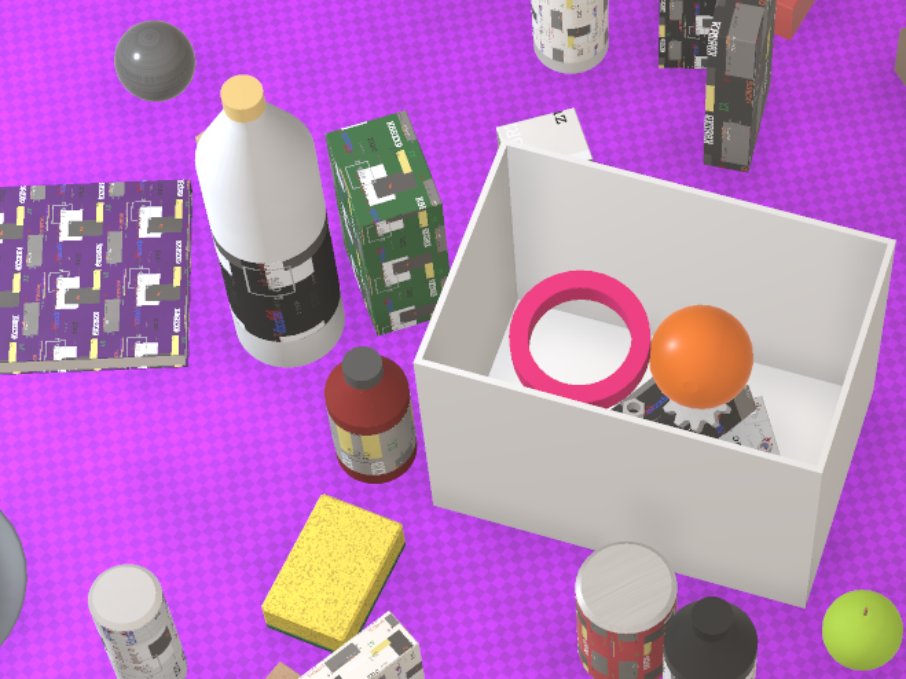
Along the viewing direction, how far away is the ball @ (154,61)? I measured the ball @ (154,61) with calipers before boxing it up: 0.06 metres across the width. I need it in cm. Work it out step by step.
Real size: about 6.0 cm (from the question)
Edges: (114, 61), (194, 61)
Apparent size = 194 - 114 = 80 px
Focal length: about 2820 px
Distance = focal length * real size / apparent size = 2820 * 6.0 / 80 = 211.5 cm
